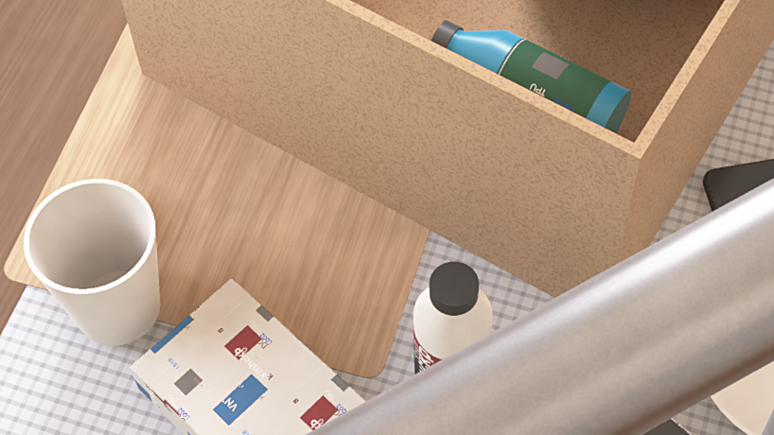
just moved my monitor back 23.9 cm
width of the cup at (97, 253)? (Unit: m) Roughly 0.078 meters.
